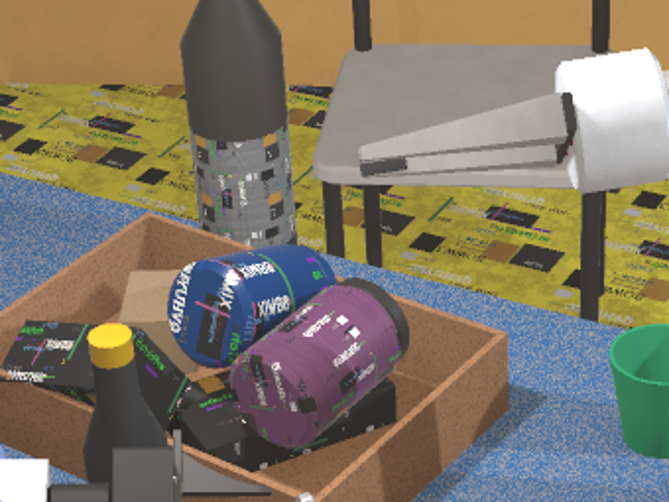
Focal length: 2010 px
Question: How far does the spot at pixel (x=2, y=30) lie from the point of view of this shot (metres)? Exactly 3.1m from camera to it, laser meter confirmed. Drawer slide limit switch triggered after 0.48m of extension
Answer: 3.1

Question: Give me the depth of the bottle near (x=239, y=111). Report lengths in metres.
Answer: 1.27

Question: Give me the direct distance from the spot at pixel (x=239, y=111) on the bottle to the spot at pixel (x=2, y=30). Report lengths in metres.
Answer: 1.9

